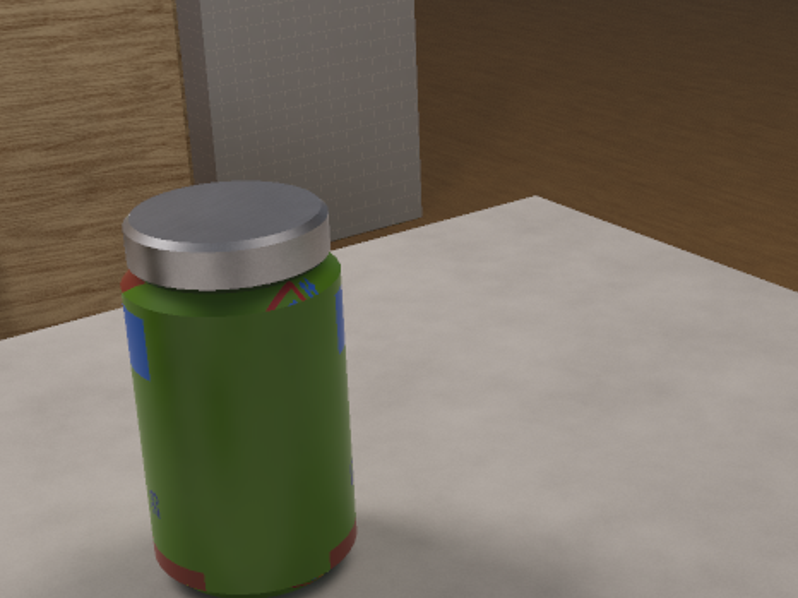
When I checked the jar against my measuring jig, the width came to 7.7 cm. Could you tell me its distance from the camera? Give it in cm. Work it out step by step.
Physical span = 7.7 cm, as given
Edges: (136, 403), (345, 377)
Span in the image = √((345 − 136)² + (403 − 377)²) = 211 px
Focal length ≈ 1390 px
Depth = focal length × physical span ÷ span in the image = 1390 × 7.7 ÷ 211 = 50.7 cm
